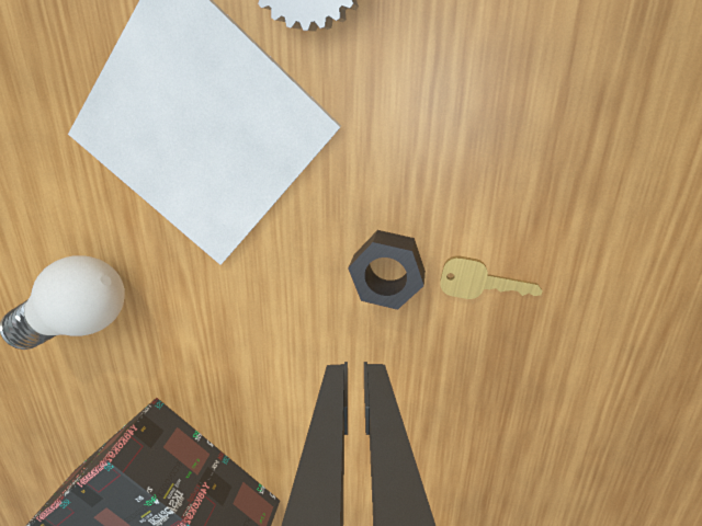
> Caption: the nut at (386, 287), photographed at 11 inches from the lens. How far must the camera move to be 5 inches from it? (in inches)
6 inches
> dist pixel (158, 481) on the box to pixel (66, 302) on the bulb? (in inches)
Approx. 6 inches
